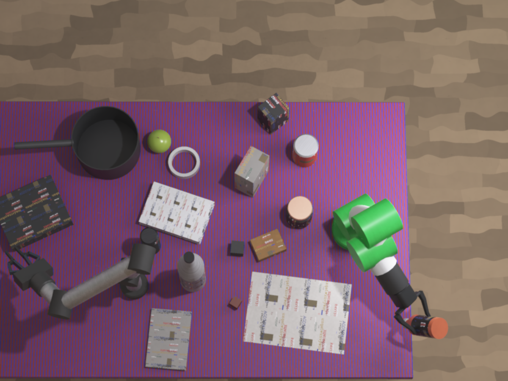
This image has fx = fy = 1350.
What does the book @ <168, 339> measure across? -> approx. 0.12 meters
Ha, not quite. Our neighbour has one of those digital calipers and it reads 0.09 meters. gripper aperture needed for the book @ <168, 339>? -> 0.09 meters
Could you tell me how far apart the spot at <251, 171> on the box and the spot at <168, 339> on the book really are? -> approx. 0.42 meters
